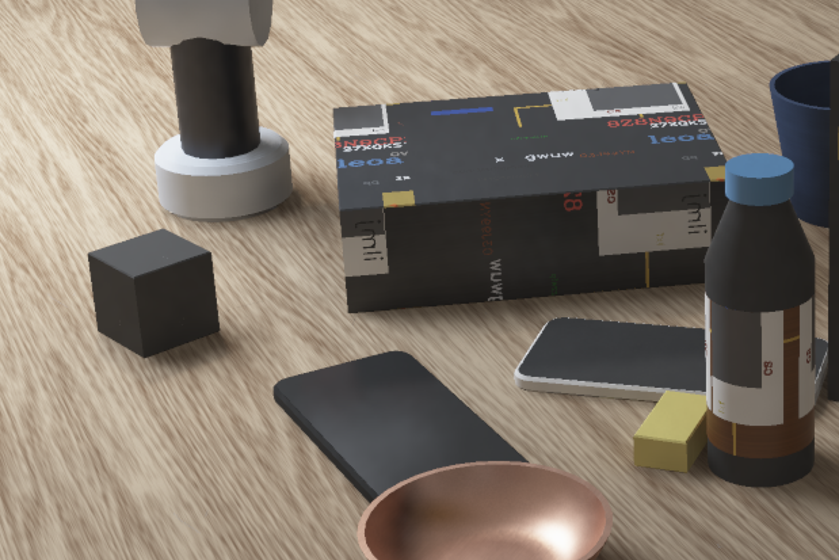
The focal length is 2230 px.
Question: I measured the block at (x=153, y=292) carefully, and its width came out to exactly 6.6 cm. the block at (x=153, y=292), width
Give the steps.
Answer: Actual size = 6.6 cm (given)
There's nothing to calculate: the width is 6.6 cm.
